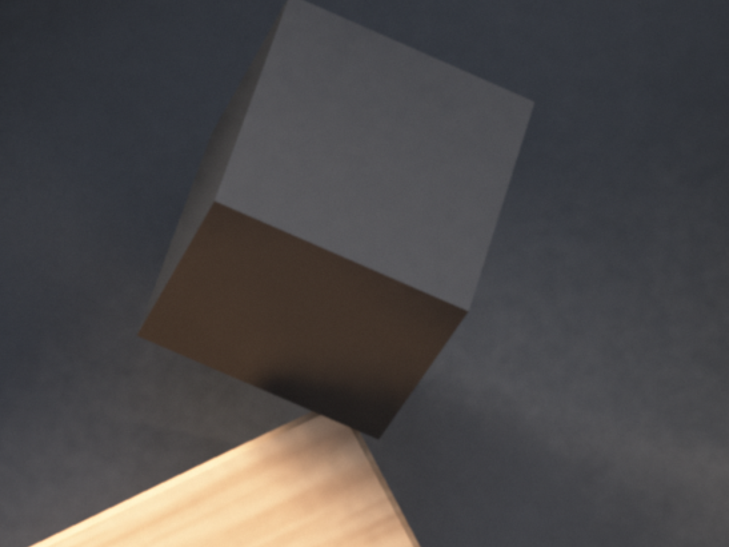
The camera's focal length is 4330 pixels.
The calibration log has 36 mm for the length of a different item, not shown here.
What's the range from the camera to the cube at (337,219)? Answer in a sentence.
Seen from the camera, the cube at (337,219) lies at a depth of 595 mm.

